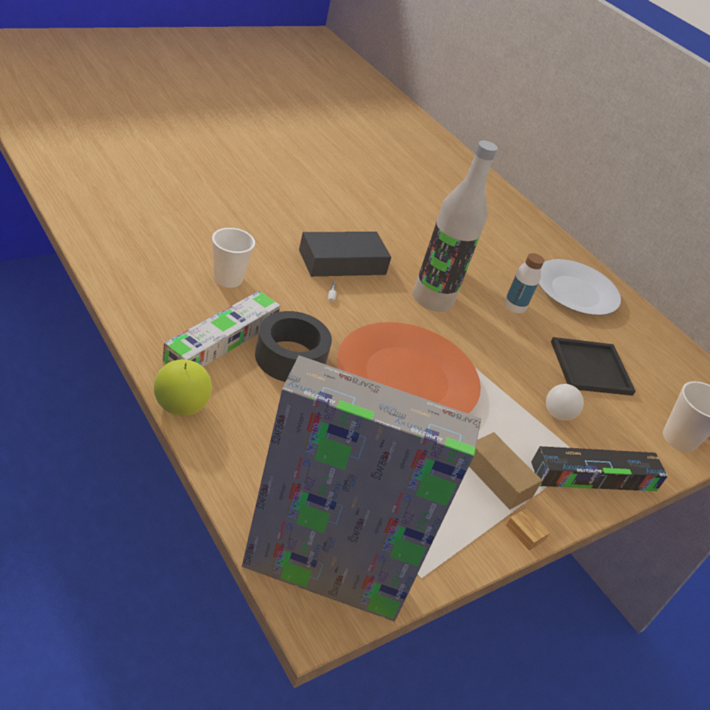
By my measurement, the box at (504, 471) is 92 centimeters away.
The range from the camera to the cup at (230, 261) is 106.9 centimeters.
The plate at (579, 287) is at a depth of 129.4 centimeters.
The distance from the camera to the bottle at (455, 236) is 108.6 centimeters.
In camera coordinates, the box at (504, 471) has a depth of 92 centimeters.
